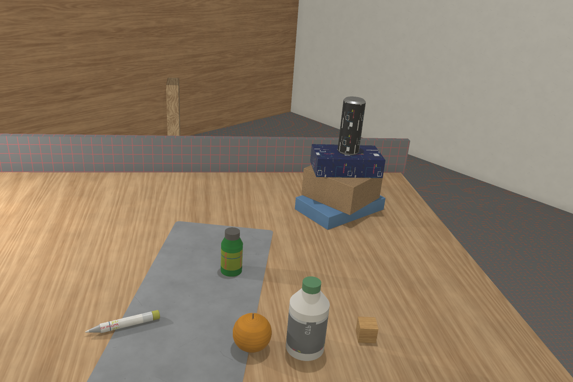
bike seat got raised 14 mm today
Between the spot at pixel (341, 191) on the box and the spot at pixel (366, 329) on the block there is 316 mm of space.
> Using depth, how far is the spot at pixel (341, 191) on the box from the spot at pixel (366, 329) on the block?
I get 316 mm.
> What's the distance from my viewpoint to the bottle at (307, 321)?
It's 614 mm away.
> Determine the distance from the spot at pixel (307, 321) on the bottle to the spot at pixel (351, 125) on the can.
I get 415 mm.
